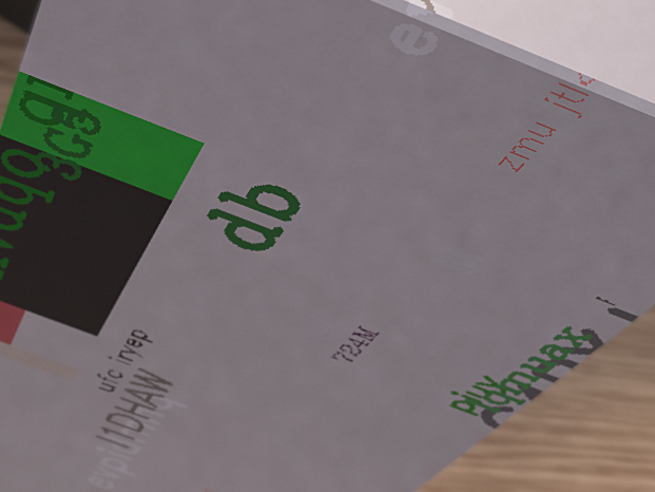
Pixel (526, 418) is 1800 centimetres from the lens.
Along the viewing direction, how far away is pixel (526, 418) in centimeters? I think there's been a mix-up: it looks like 34.8 centimetres, not 1800 centimetres.
